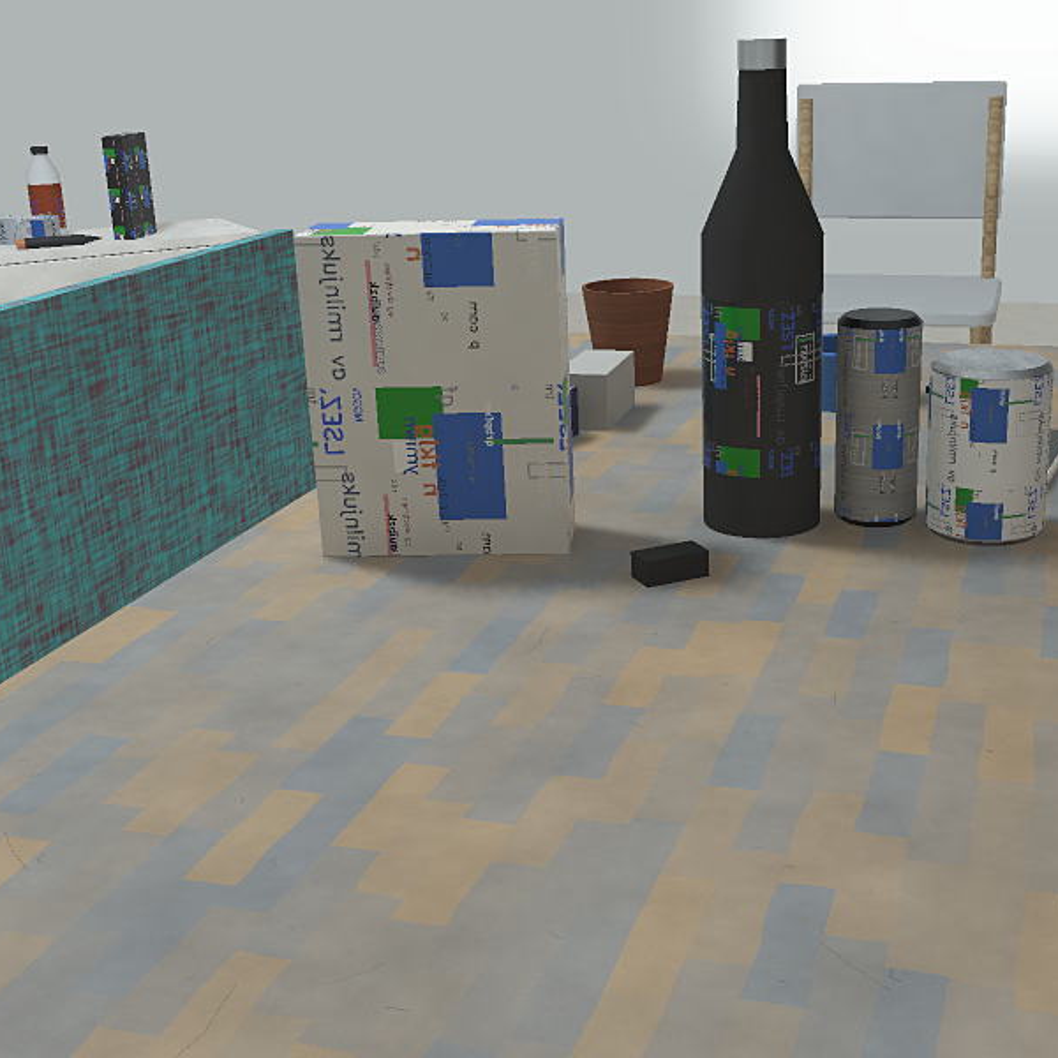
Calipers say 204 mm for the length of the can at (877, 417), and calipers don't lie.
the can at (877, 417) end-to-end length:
204 mm
